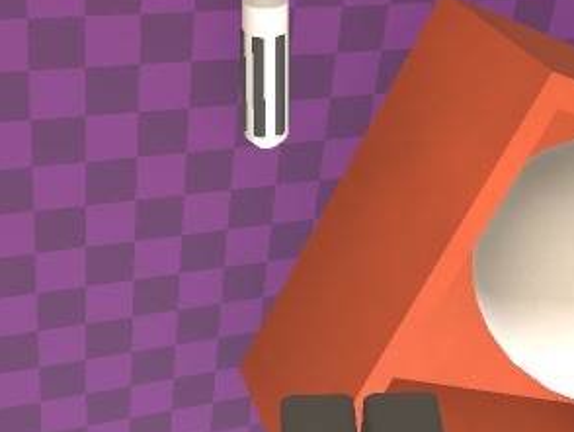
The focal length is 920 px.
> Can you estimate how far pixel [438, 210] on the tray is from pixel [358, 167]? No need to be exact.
About 4cm.
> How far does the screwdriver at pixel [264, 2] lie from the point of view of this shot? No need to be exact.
21cm or so.
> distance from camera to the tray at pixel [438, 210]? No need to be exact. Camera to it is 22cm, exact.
The camera is 22cm from the tray at pixel [438, 210].
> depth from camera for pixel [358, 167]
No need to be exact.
25cm from the camera.
